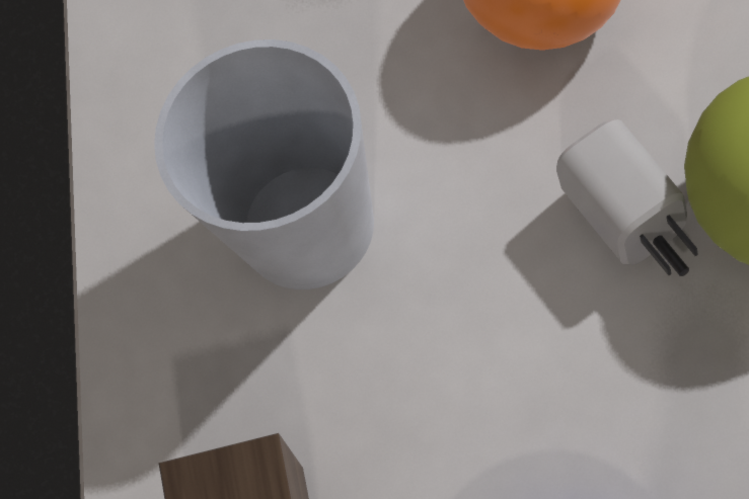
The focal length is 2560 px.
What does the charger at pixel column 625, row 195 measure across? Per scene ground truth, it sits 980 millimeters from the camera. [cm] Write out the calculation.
Distance from the camera: about 98.0 cm (from the question)
Endpoints: (598, 234), (668, 177)
Apparent size = sqrt((668 - 598)^2 + (234 - 177)^2) = 90 px
Real size = distance from the camera * apparent size / focal length = 98.0 * 90 / 2560 = 3.4 cm
